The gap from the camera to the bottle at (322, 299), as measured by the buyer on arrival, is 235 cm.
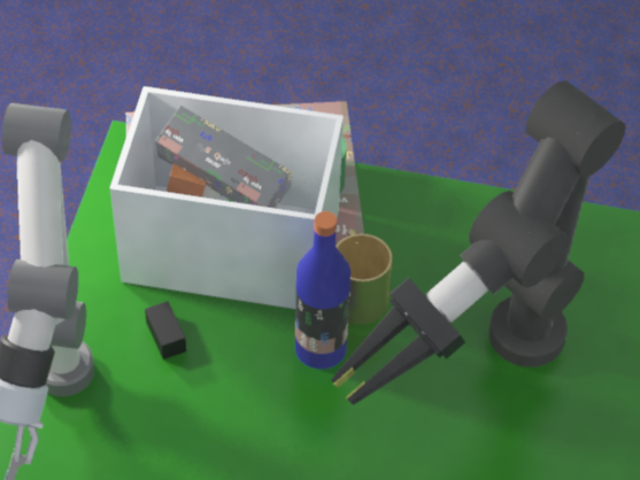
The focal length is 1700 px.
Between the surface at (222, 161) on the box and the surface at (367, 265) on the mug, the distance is 29 cm.
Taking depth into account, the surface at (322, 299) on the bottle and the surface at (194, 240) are 23 cm apart.
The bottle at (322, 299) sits 235 cm from the camera.
